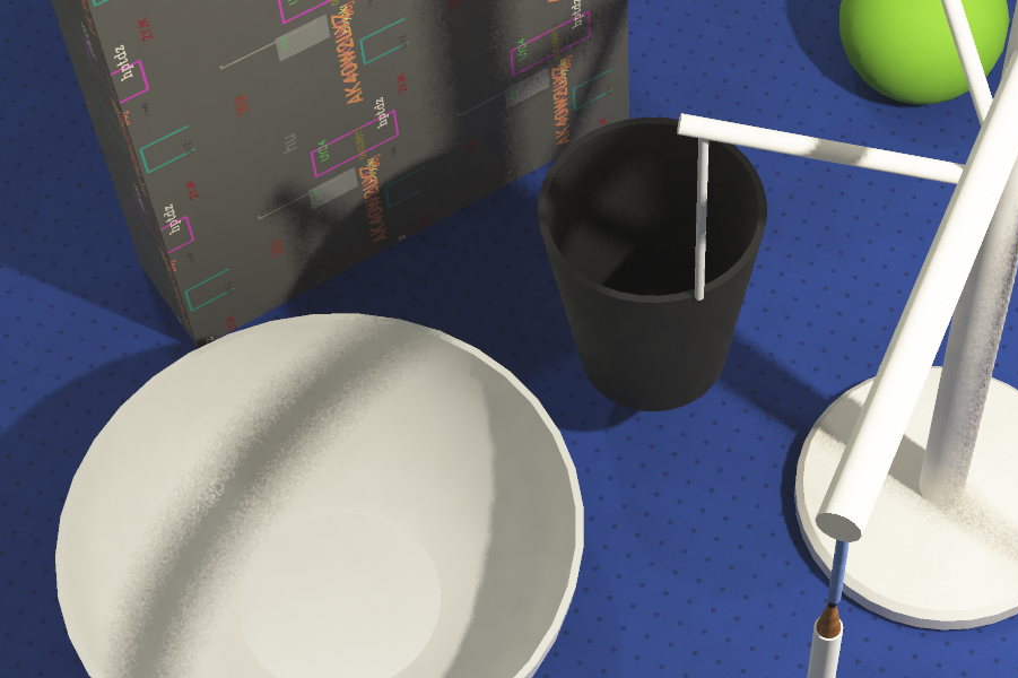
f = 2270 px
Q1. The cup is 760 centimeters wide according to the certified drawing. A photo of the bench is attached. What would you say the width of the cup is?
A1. About 7.8 centimeters, going by the photo. Is 760 centimeters a typo?

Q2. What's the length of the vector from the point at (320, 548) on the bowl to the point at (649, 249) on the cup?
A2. 17.9 centimeters

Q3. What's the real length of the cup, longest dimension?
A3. 11.1 centimeters

